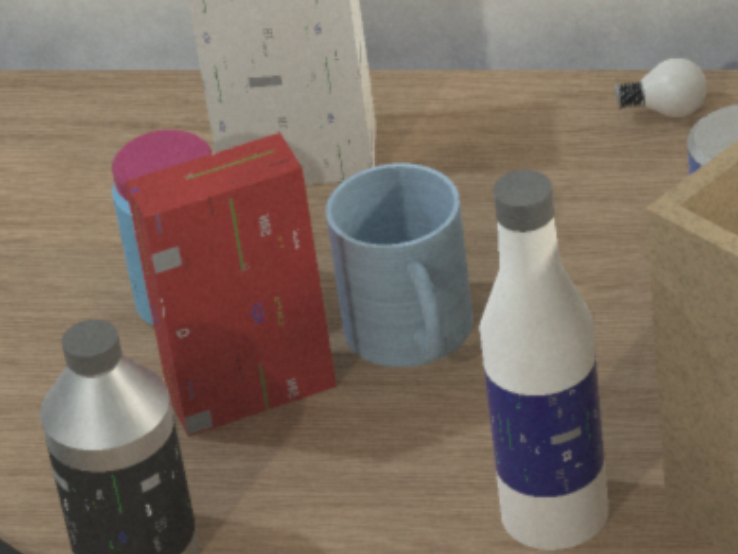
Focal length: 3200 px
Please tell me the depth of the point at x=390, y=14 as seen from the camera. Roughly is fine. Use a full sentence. The distance between the lens and the point at x=390, y=14 is 2.1 m.
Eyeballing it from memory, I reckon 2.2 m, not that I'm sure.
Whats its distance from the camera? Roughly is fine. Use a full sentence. The distance from the camera to the point at x=390, y=14 is 2.1 m.
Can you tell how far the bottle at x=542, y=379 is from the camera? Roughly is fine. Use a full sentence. Relative to the camera, the bottle at x=542, y=379 sits at a depth of 1.7 m.
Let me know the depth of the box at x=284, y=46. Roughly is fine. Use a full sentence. The scene depth at the box at x=284, y=46 is 2 m.
